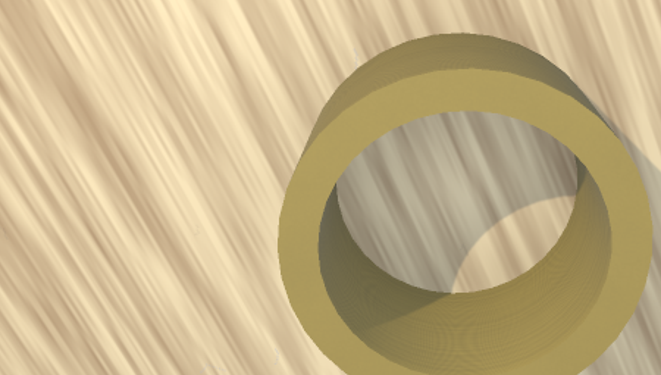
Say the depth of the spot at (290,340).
~27.7 centimeters
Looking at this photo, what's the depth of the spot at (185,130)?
~25.4 centimeters
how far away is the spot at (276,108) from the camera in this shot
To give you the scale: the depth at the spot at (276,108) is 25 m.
25 m can't be right. It looks like about 24.8 centimeters.
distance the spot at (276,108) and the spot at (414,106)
~6.6 centimeters
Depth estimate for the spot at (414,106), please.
~19.4 centimeters
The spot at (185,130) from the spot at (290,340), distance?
~8 centimeters
